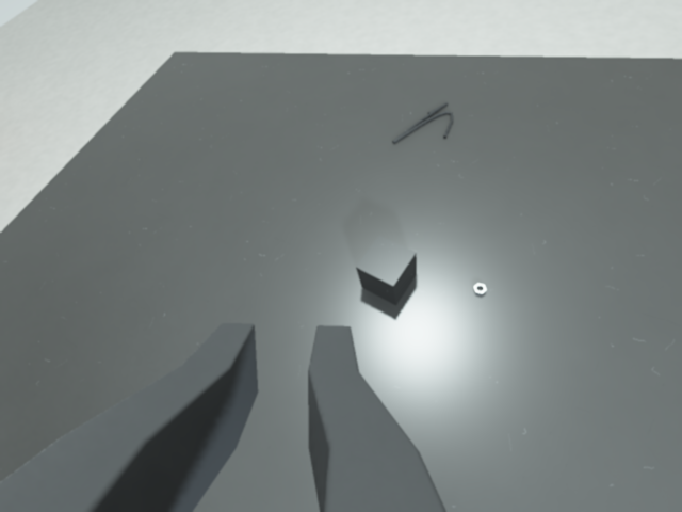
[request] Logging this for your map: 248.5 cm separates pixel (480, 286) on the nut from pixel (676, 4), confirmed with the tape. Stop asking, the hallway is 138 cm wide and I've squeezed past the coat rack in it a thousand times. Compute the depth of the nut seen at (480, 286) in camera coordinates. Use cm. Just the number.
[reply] 35.9
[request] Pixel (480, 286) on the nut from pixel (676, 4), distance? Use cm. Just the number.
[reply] 248.5
